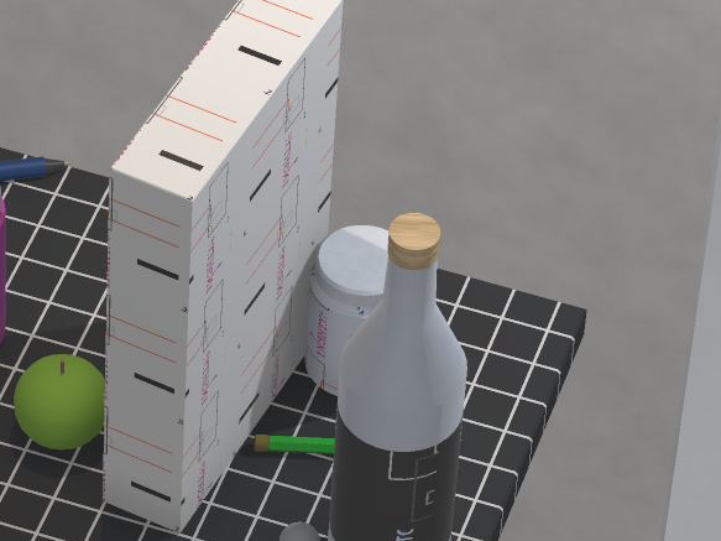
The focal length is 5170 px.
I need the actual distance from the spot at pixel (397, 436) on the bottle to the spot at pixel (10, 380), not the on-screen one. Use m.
0.34 meters.
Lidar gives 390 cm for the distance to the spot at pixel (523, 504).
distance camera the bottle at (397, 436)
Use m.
2.96 meters.
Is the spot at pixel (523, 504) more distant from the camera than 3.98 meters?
No.
